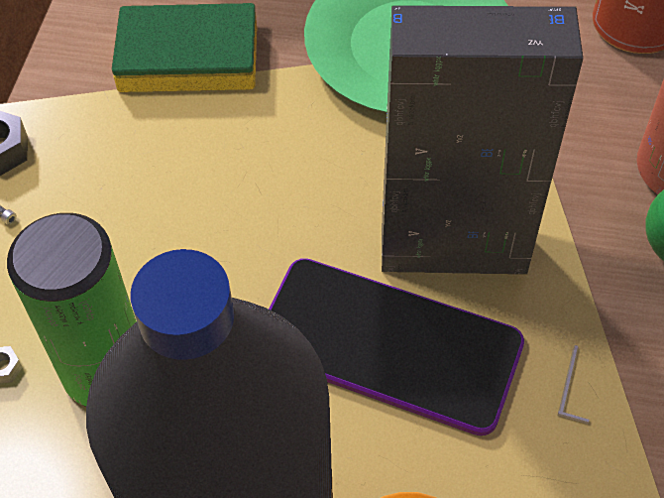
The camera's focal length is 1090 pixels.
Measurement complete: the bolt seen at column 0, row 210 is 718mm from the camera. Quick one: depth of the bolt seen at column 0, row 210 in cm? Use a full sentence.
Measured from the camera, the bolt seen at column 0, row 210 is 71.8cm away.
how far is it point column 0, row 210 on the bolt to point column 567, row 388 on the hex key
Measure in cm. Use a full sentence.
The Euclidean distance from point column 0, row 210 on the bolt to point column 567, row 388 on the hex key measures 38cm.
